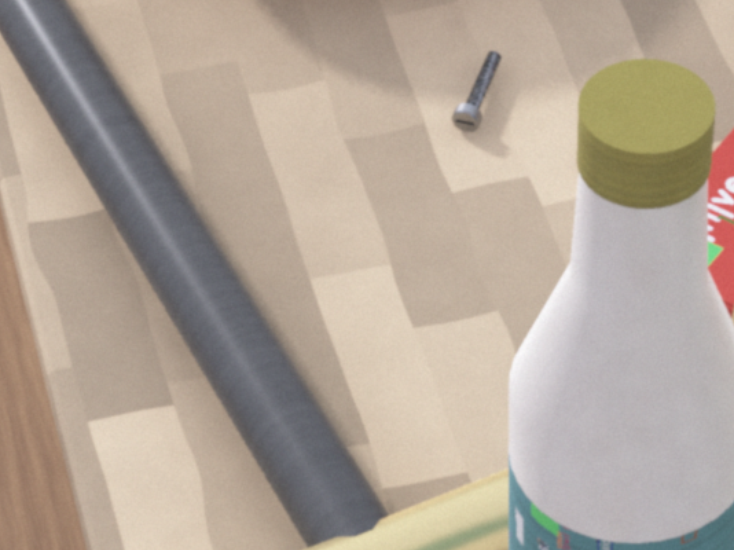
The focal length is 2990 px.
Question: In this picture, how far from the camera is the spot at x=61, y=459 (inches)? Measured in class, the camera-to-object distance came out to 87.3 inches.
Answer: 87.3 inches

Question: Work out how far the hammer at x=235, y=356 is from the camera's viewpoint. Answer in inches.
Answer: About 42.6 inches

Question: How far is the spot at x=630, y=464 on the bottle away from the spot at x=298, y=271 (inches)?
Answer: About 12.6 inches

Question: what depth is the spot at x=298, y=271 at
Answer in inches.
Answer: About 45.3 inches

